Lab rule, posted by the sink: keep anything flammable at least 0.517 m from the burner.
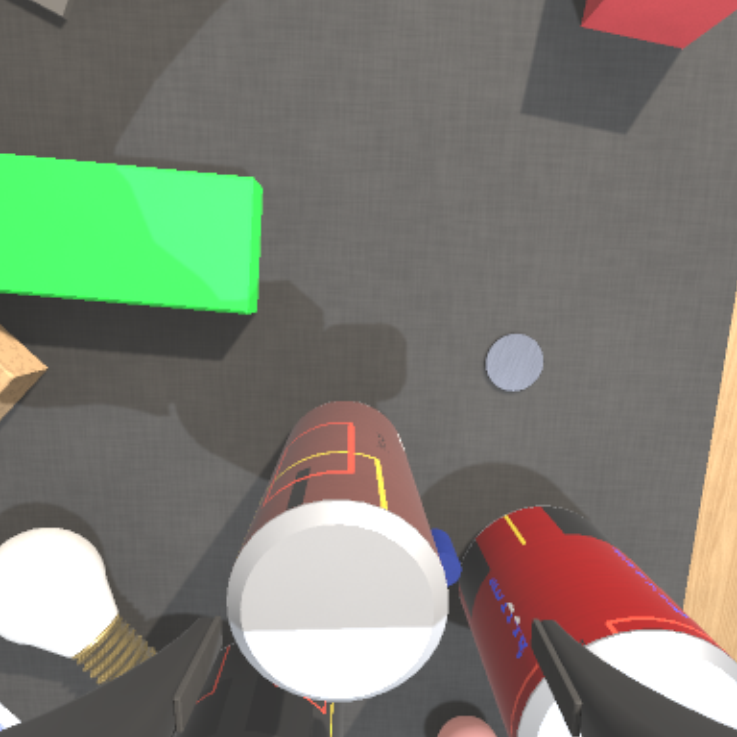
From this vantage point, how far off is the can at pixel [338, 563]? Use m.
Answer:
Around 0.131 m.
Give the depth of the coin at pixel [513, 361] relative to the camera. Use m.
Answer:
Around 0.26 m.
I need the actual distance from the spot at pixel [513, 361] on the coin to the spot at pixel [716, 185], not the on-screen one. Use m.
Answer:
Around 0.108 m.
